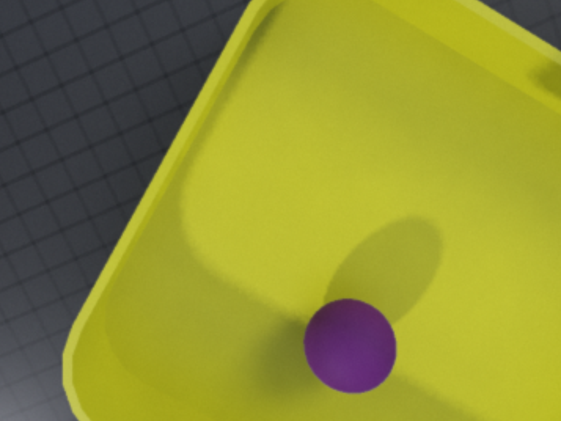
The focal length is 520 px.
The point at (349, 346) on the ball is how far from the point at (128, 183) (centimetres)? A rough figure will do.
From the point at (349, 346) on the ball to the point at (128, 183) it is 8 cm.
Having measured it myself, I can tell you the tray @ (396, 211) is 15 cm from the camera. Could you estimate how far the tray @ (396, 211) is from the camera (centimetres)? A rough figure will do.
The distance between the lens and the tray @ (396, 211) is 15 cm.
